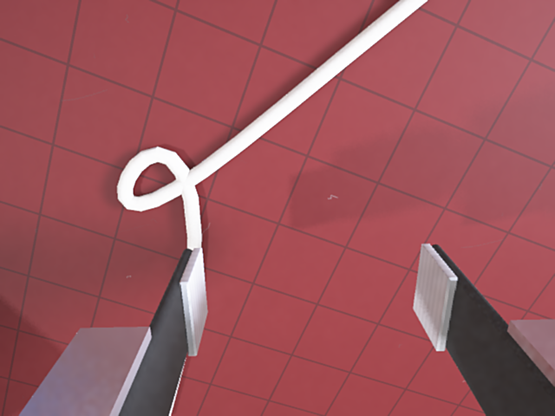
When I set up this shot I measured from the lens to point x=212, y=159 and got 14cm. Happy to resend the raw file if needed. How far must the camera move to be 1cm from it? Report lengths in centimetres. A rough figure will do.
13
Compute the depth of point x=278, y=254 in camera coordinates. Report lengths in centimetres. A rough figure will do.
16
